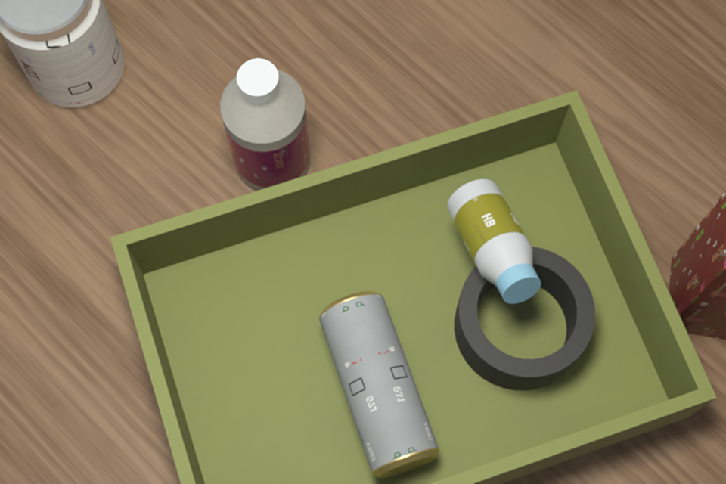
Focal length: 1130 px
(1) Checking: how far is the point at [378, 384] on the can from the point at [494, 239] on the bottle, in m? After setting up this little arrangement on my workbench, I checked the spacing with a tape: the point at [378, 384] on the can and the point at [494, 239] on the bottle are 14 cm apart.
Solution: 0.14 m
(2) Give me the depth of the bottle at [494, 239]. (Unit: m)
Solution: 0.849 m
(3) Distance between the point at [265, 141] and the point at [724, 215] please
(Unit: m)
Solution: 0.342 m
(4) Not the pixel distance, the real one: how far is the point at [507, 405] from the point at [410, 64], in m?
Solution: 0.316 m
